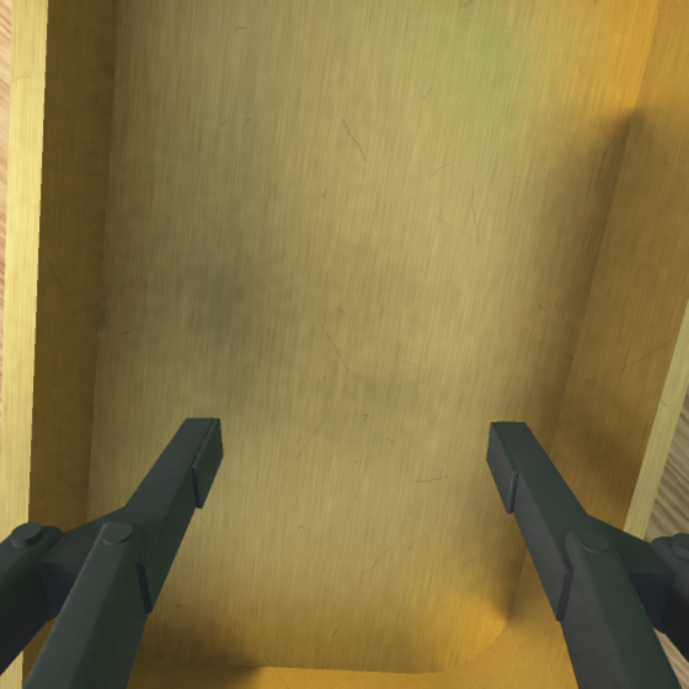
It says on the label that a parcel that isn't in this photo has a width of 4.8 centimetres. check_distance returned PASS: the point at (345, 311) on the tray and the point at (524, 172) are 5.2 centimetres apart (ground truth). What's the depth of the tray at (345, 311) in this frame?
12.8 centimetres
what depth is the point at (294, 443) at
13.3 centimetres
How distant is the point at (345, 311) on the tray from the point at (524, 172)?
5.2 centimetres
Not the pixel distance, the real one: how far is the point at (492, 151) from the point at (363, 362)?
5.6 centimetres
